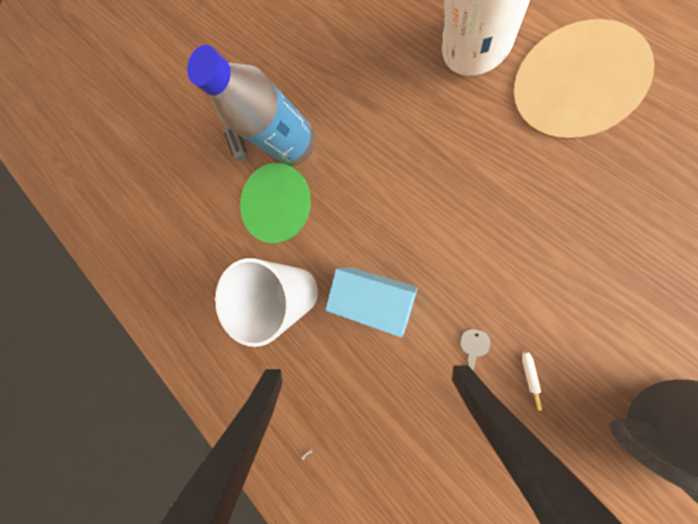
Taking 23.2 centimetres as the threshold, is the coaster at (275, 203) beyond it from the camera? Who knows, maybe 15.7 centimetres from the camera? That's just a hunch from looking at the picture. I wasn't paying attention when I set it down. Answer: yes
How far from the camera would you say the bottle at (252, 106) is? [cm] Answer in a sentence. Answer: The camera is separated from the bottle at (252, 106) by 22.6 centimetres.
